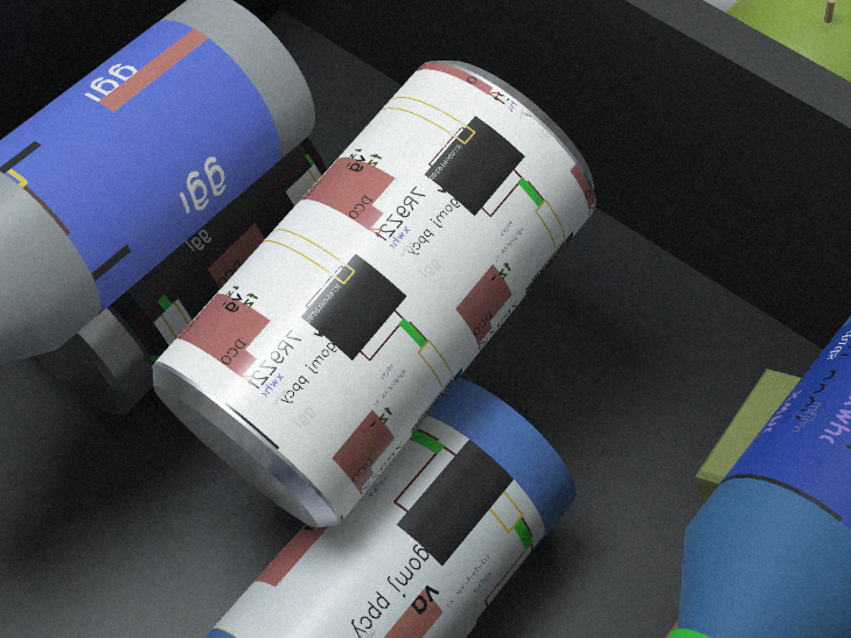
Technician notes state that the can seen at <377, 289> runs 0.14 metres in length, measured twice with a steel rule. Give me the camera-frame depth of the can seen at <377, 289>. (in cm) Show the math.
Actual size = 14.0 cm (from the question)
Edges: (228, 464), (536, 105)
Size in the image = sqrt((536 - 228)^2 + (464 - 105)^2) = 473 px
Focal length ≈ 1780 px
Depth = focal length * actual size / size in the image = 1780 * 14.0 / 473 = 52.7 cm
